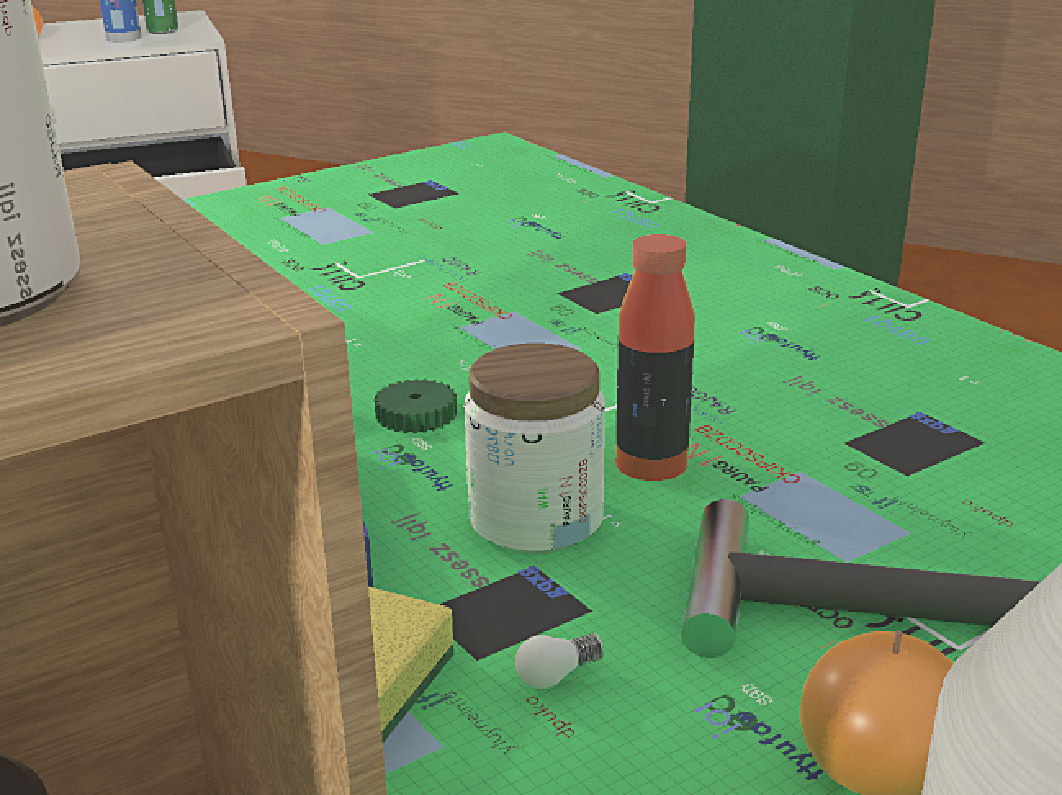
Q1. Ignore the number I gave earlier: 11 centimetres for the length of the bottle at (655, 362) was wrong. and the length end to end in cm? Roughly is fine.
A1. 15 centimetres

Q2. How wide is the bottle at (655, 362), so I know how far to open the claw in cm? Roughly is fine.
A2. 4 centimetres

